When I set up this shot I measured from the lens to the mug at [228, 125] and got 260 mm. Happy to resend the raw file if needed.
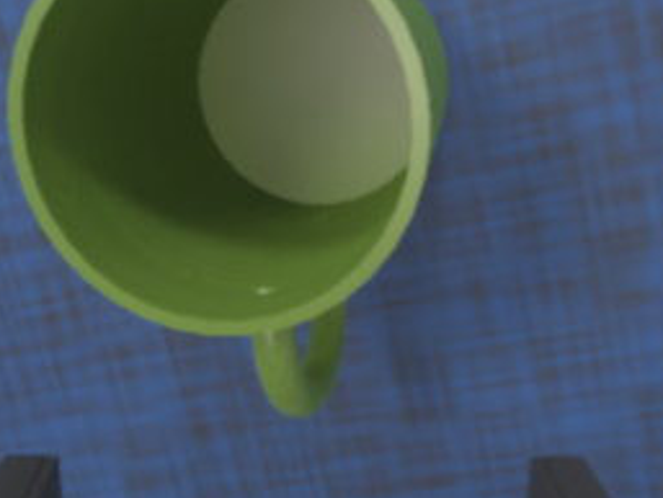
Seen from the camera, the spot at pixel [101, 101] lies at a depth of 190 mm.
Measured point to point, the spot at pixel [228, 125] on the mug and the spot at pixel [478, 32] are 83 mm apart.
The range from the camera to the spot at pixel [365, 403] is 283 mm.
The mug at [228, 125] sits 260 mm from the camera.
